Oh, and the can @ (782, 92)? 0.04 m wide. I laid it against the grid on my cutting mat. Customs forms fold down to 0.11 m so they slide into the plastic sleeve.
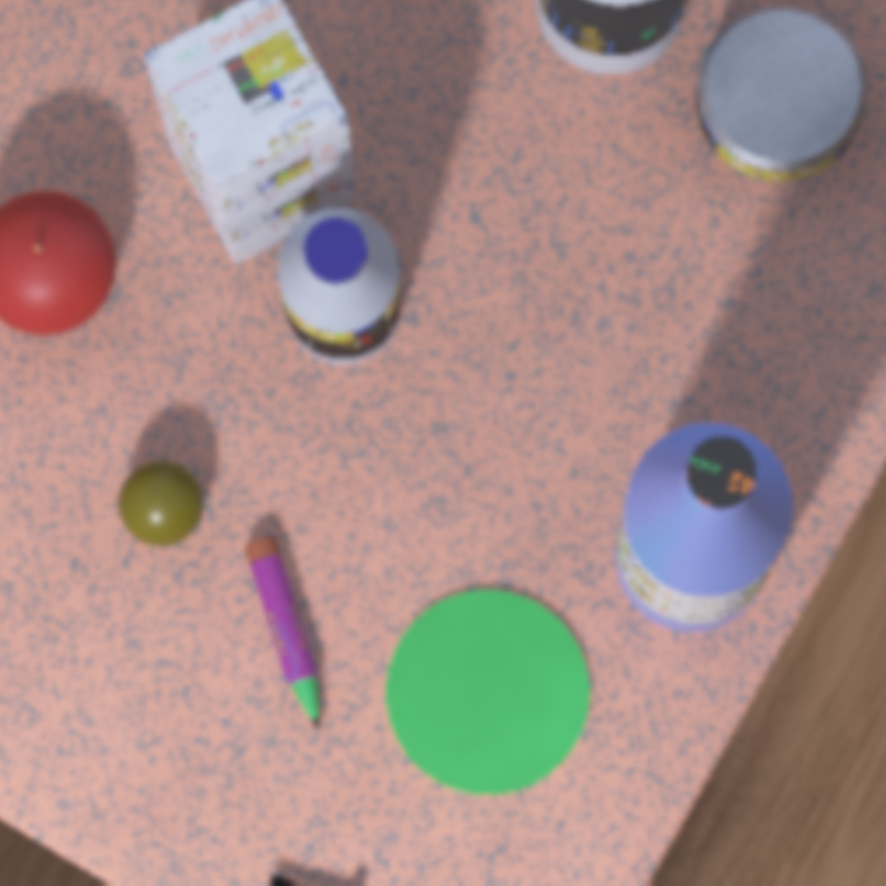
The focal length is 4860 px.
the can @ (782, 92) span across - 0.04 m
